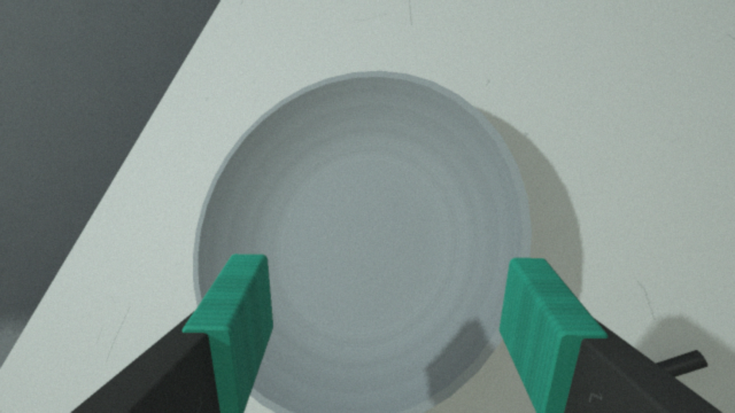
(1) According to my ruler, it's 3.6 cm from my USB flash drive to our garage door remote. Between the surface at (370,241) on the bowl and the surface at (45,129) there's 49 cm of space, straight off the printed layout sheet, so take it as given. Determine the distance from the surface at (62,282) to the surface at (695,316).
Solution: 29.9 cm
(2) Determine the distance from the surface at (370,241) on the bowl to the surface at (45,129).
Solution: 49 cm
